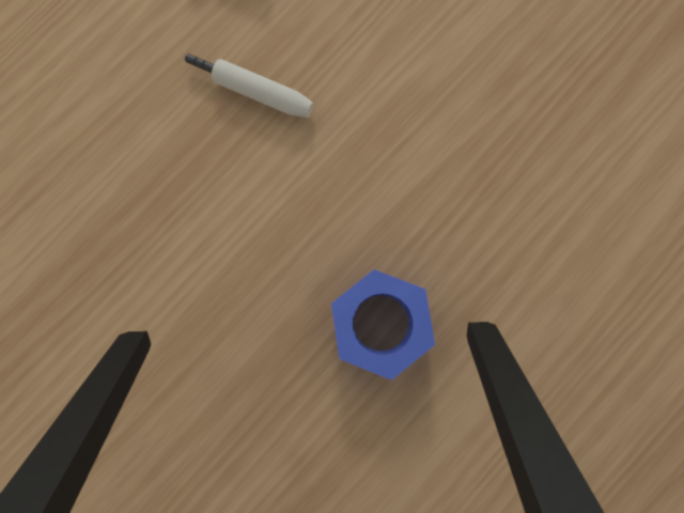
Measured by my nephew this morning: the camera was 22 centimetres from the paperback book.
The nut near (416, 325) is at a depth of 15.7 centimetres.
